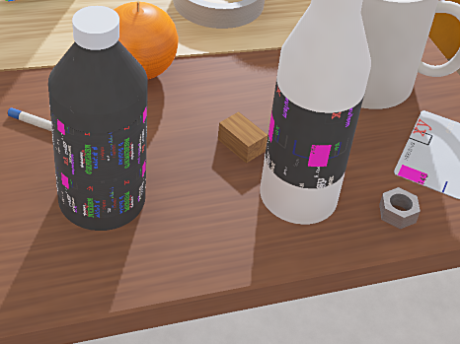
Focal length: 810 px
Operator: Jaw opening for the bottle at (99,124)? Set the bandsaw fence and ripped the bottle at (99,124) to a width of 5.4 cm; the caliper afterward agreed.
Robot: 5.4 cm
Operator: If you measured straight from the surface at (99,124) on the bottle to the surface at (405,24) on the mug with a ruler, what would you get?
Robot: 22.9 cm
